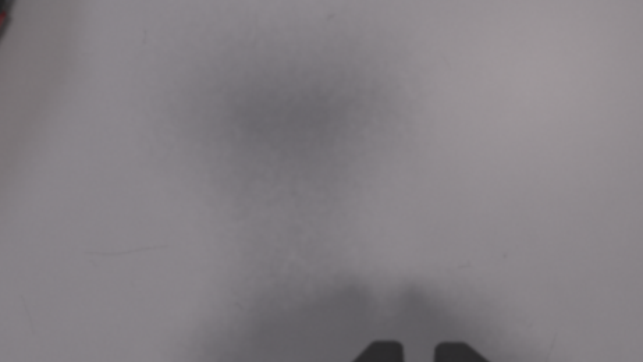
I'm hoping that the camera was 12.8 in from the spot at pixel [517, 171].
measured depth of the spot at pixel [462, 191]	5.9 in.
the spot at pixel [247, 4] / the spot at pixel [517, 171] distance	3.3 in.
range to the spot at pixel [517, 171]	5.8 in.
